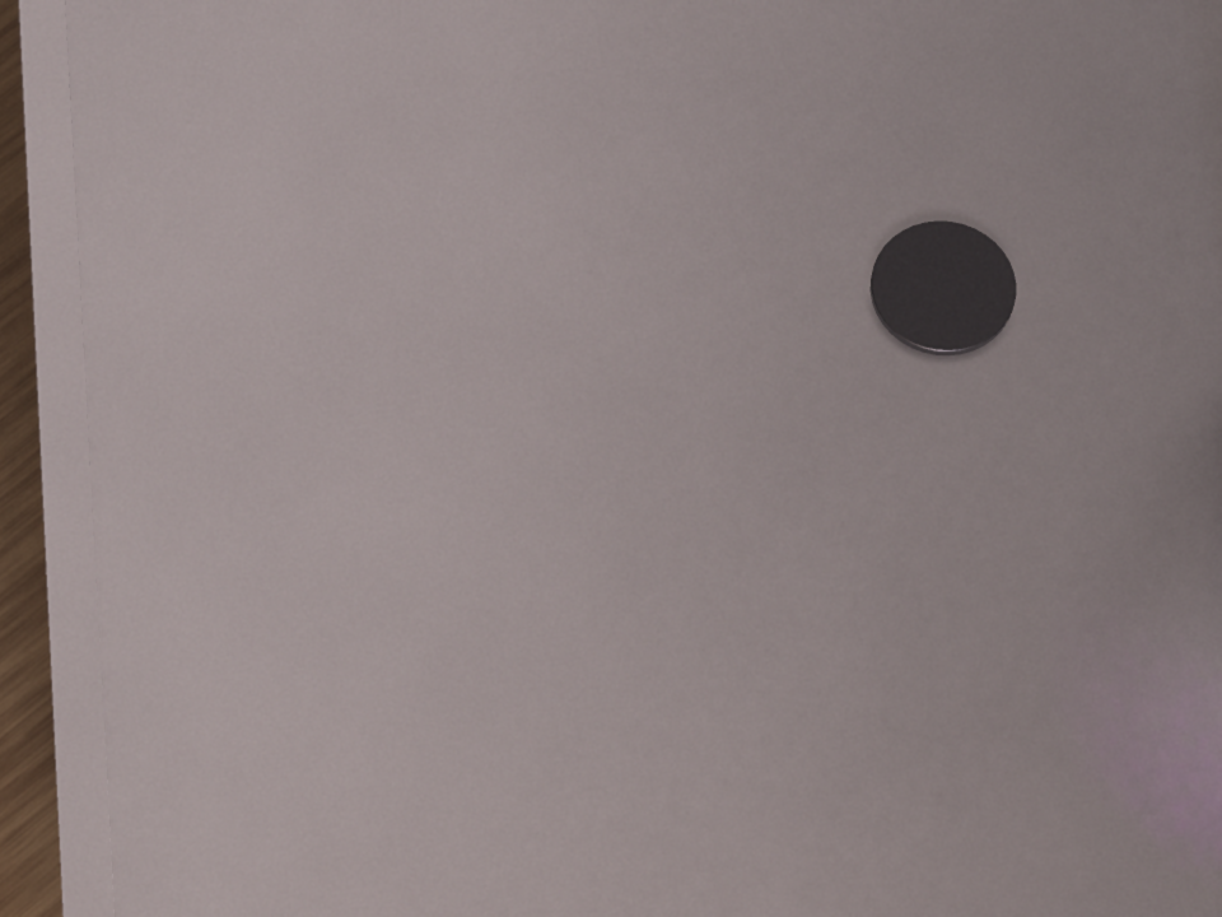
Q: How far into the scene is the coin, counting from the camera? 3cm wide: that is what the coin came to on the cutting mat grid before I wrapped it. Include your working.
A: Actual span = 3.0 cm (from the question)
Edges: (871, 287), (1015, 287)
Span in pixels = 1015 − 871 = 144 px
Focal length ≈ 3710 px
Distance = focal length × actual span ÷ span in pixels = 3710 × 3.0 ÷ 144 = 77.3 cm
